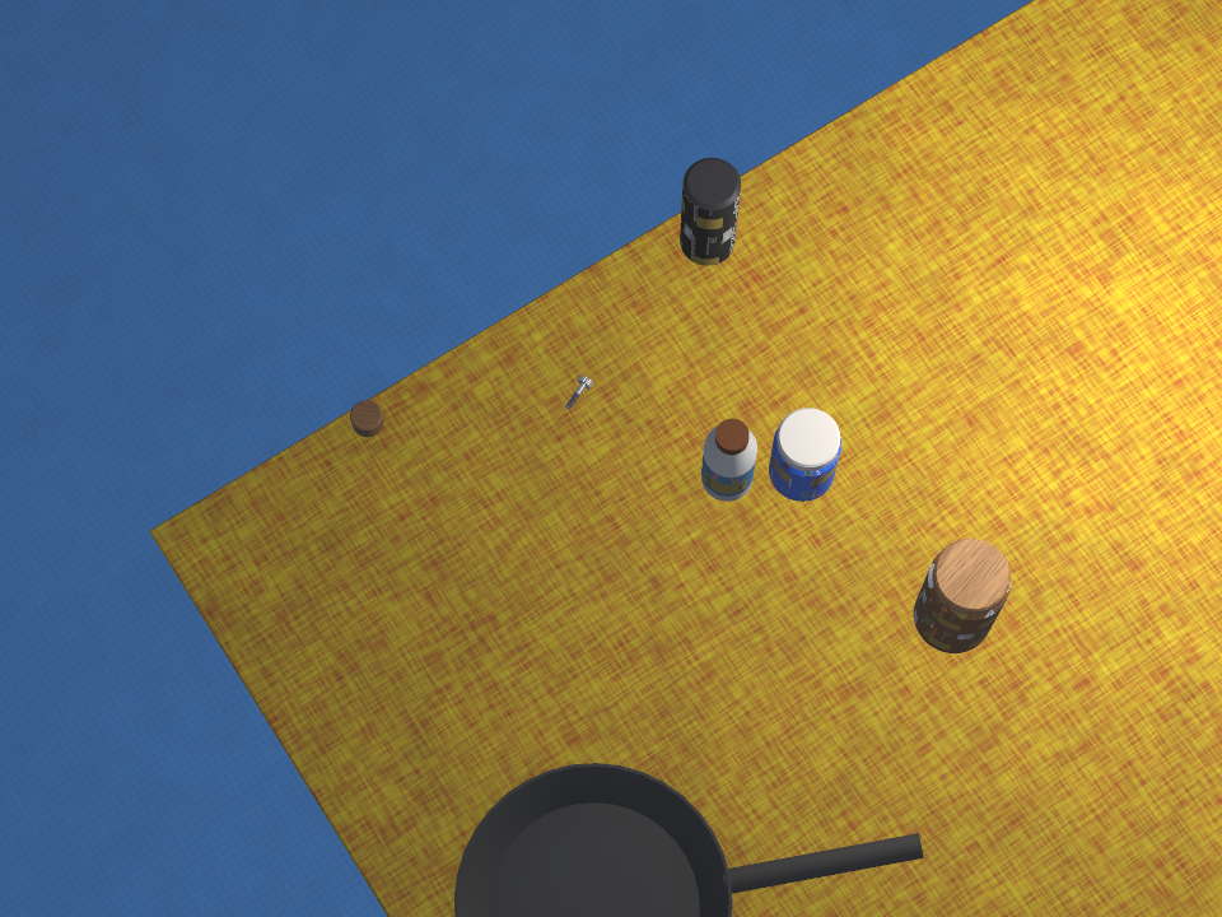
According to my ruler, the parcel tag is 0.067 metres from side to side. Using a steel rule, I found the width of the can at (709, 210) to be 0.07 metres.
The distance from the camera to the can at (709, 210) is 3.04 metres.
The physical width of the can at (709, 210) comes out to 0.07 metres.
